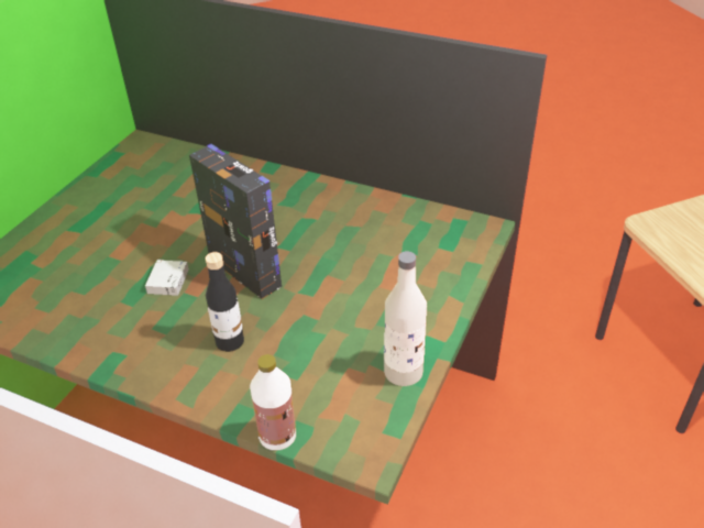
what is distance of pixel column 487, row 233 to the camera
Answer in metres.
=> 1.81 m
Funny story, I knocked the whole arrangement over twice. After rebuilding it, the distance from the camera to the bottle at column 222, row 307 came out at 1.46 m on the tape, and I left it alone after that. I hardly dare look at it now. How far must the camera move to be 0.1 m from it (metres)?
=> 1.36 m
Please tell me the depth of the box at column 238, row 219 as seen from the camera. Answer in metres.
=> 1.55 m
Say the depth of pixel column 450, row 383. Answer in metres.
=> 2.23 m
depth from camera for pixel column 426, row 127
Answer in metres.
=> 1.78 m
